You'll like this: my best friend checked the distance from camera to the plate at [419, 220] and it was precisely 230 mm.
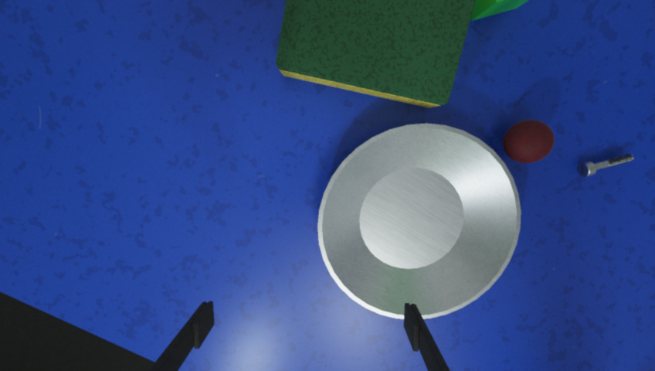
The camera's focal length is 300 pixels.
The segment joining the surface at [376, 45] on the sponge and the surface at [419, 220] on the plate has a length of 129 mm.
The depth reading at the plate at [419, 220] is 230 mm.
